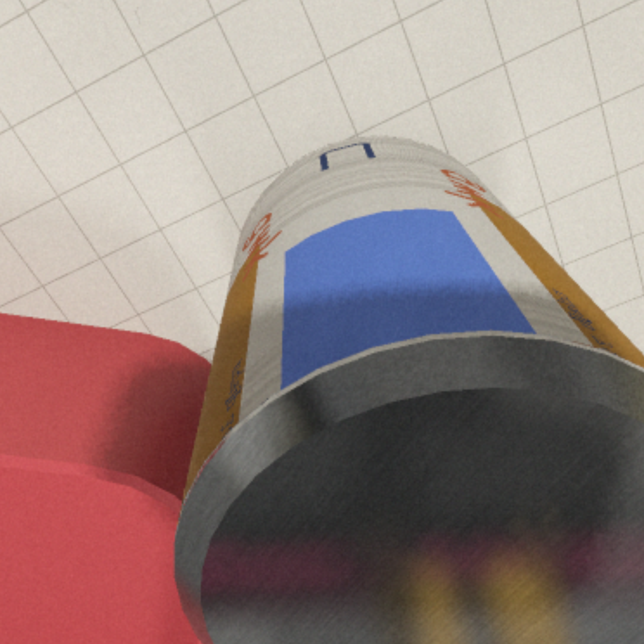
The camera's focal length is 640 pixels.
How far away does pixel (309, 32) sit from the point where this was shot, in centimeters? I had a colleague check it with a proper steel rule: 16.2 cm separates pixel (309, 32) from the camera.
16.2
